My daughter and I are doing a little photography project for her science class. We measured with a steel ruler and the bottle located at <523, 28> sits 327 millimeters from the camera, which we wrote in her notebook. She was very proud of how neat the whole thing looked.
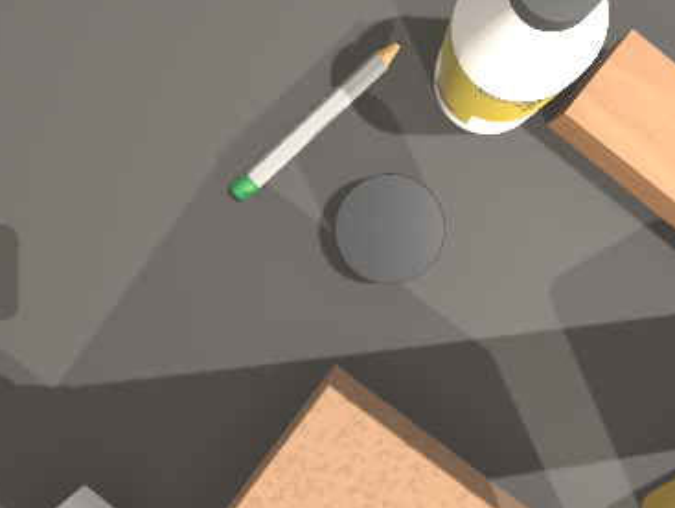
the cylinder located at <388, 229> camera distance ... 471 millimeters.
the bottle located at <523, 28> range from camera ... 327 millimeters.
